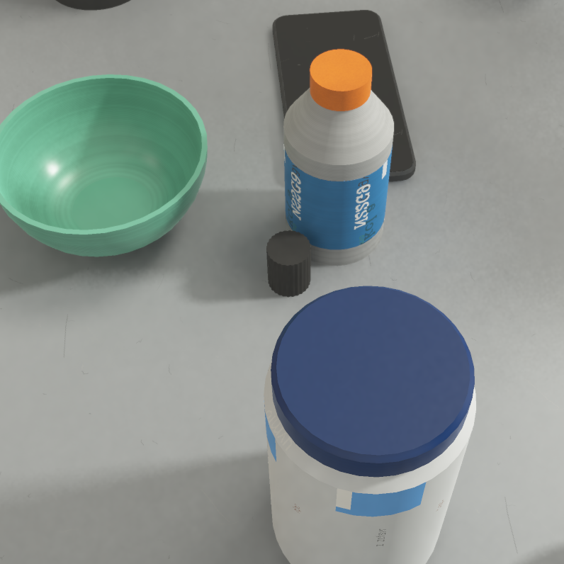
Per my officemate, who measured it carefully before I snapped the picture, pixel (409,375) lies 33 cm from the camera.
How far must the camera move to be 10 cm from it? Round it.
23 cm.
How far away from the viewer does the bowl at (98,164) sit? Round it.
Around 57 cm.
